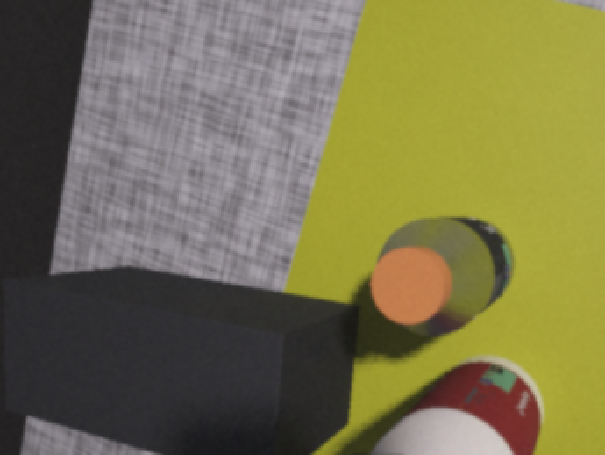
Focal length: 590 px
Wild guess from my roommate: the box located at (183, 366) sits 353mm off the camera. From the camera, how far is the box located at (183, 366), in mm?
Roughly 300 millimeters from the viewpoint.
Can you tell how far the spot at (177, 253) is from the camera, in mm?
423 millimeters, roughly.
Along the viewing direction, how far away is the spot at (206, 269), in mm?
I'd estimate 413 millimeters.
